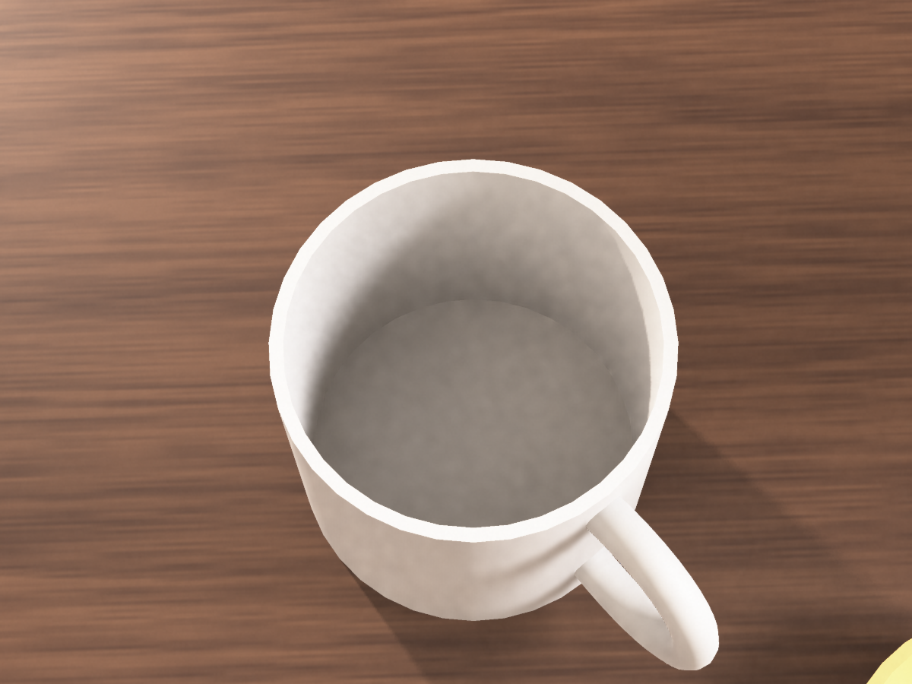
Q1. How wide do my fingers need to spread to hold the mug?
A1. around 7.9 cm

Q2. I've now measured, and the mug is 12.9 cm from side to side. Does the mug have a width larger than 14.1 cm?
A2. nope

